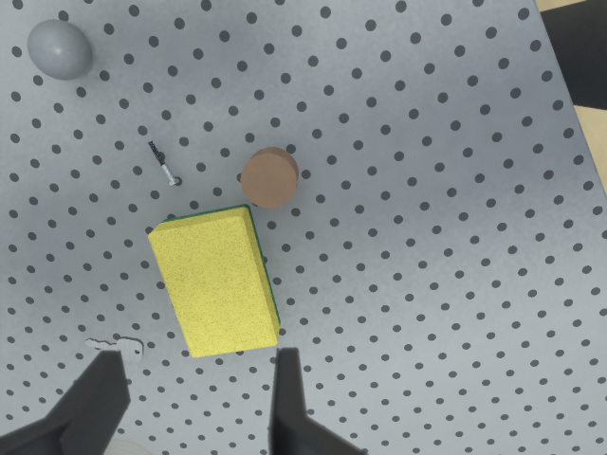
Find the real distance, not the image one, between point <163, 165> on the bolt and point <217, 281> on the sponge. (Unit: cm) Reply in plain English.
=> Roughly 8 cm.
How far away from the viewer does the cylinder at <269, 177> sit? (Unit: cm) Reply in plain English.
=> That's 25.4 cm.
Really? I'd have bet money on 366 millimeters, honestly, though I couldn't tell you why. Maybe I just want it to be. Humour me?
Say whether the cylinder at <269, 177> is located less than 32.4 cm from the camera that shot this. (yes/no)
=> yes
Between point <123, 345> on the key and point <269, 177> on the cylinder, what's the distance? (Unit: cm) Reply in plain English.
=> Looks like 17.8 cm.
